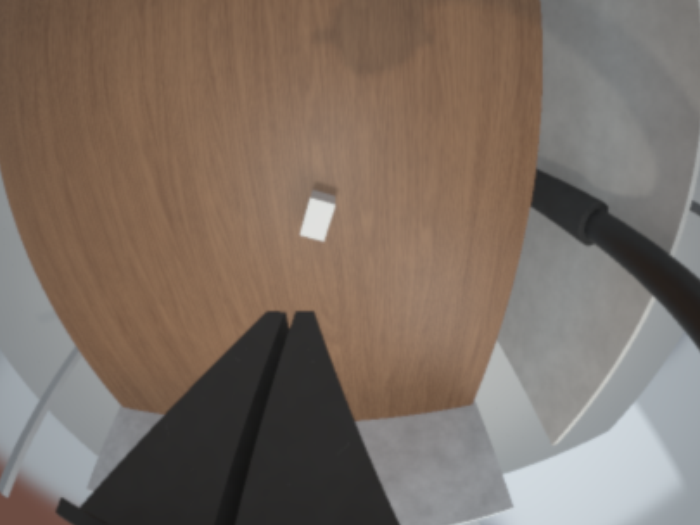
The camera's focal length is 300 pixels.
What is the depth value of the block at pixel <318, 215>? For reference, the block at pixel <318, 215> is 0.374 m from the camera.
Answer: 0.374 m
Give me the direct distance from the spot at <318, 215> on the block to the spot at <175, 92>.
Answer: 0.265 m
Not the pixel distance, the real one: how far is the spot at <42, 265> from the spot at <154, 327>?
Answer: 0.333 m
